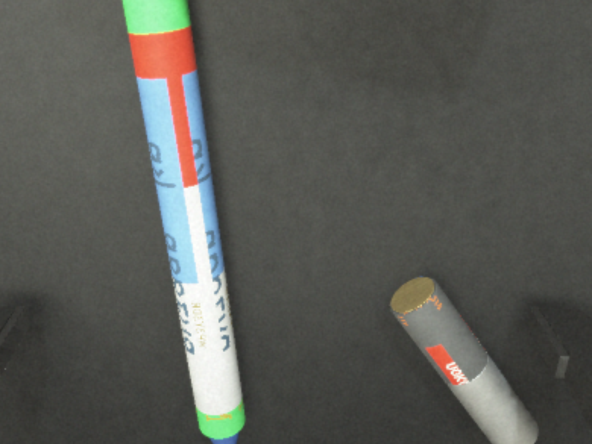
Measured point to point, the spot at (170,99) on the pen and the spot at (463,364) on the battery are 0.075 m apart.
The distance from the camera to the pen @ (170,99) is 0.103 m.
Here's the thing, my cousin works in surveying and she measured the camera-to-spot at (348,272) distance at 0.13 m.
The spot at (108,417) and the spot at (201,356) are 0.038 m apart.
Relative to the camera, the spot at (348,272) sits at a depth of 0.13 m.
